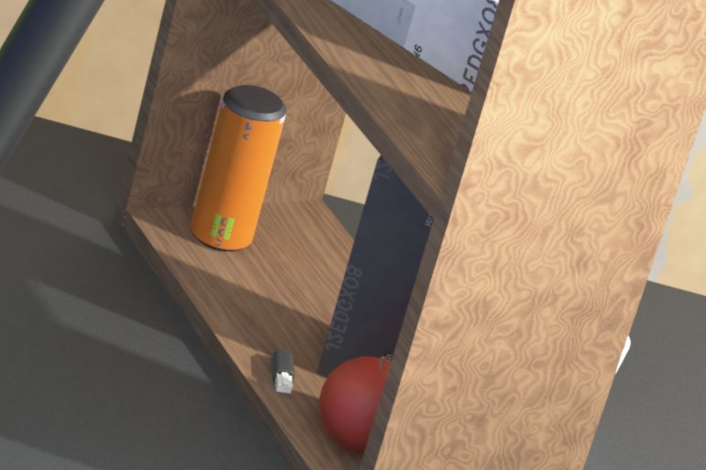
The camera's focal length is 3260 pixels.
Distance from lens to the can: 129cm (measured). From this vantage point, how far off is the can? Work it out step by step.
Depth = 129.0 cm (given)
Answer: 129.0 cm
